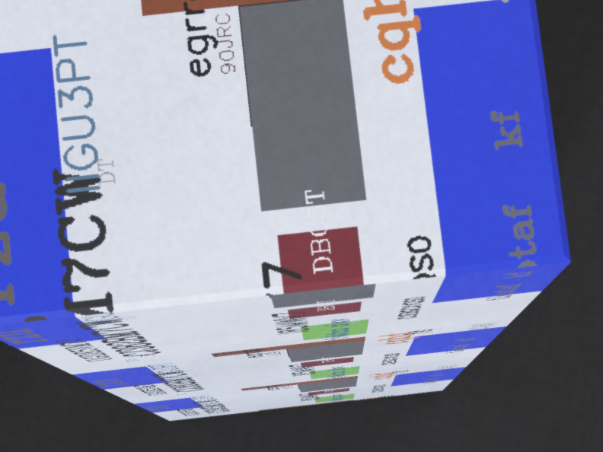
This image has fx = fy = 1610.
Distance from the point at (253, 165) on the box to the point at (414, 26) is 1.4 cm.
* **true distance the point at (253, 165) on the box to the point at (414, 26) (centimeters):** 1.4
